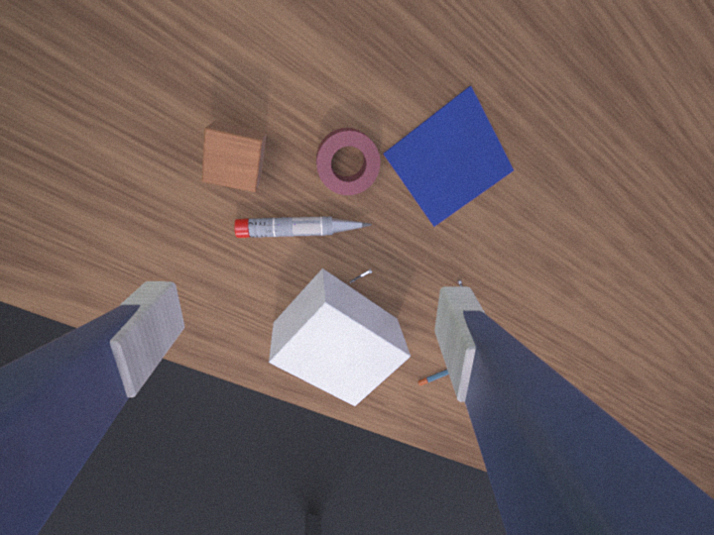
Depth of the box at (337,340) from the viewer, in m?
0.365 m
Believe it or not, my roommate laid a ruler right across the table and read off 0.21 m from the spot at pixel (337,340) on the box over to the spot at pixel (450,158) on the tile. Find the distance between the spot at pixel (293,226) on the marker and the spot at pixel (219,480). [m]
2.174 m
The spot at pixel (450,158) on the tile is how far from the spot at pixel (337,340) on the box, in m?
0.21 m
